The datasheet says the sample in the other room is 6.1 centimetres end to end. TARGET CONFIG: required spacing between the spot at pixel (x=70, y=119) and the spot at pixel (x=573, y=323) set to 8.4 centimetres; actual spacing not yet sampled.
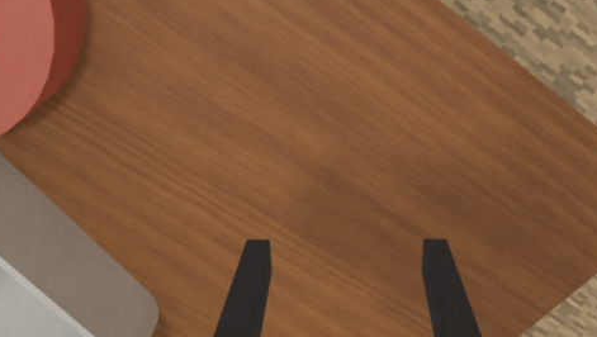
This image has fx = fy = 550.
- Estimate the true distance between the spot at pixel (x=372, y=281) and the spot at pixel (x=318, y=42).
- Approx. 12 centimetres
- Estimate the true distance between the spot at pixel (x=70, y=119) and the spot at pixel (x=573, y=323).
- Approx. 136.9 centimetres
